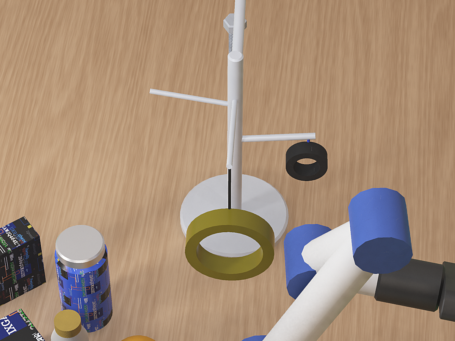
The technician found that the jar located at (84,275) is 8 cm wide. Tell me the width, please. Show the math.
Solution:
Real span ≈ 8.0 cm (as stated)
Answer: 8.0 cm
